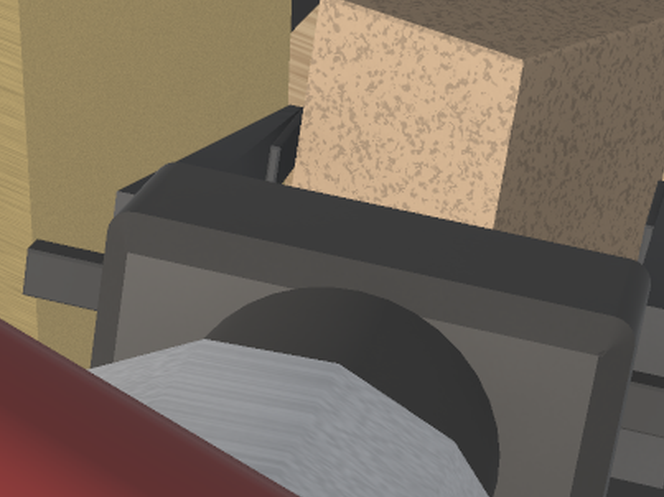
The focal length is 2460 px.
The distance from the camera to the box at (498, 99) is 47.4 cm.
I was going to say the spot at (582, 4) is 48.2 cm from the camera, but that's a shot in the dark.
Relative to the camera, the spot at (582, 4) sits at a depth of 51.7 cm.
